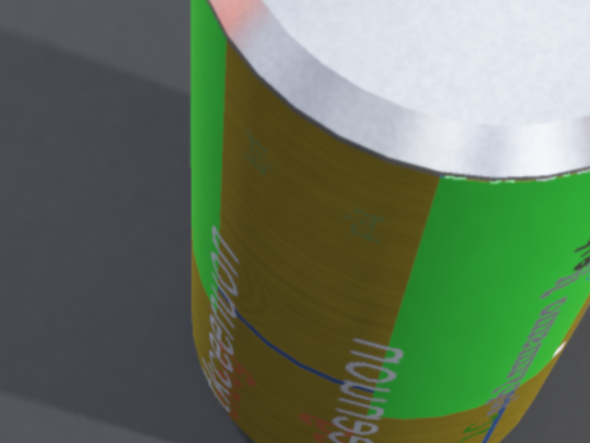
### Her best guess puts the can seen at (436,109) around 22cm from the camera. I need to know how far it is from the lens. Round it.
16cm

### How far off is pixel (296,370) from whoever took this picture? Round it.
22cm

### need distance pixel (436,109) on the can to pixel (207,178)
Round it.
5cm

